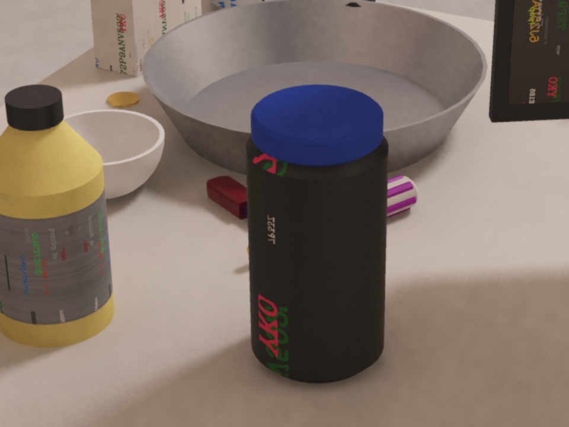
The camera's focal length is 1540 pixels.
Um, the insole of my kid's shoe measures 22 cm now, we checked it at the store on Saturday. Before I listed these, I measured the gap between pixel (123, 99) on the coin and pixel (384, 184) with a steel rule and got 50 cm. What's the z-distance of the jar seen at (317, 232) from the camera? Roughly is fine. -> 98 cm
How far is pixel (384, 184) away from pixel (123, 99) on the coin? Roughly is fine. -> 50 cm
